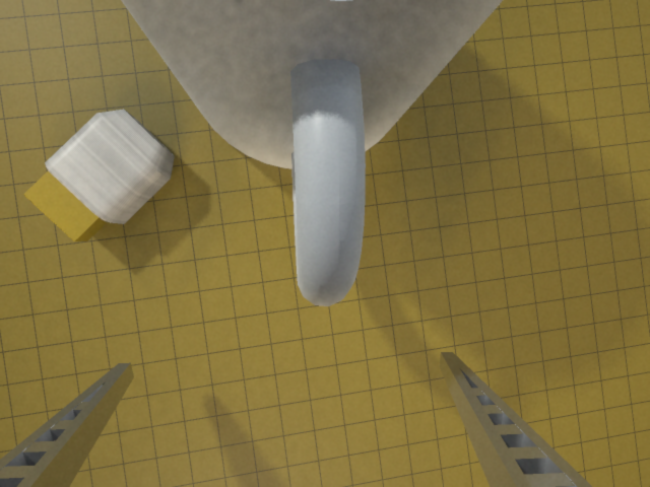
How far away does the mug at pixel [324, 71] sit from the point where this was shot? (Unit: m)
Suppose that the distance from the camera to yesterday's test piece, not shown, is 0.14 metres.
0.05

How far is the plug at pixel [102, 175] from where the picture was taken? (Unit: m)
0.11

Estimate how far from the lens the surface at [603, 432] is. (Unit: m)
0.14

